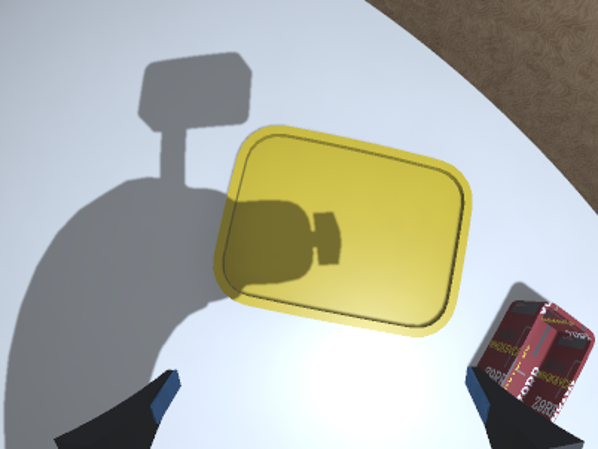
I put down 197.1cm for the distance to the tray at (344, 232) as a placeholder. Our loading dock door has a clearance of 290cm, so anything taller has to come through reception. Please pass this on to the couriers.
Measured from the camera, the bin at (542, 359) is 30.4cm away.
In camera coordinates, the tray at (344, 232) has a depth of 32.6cm.
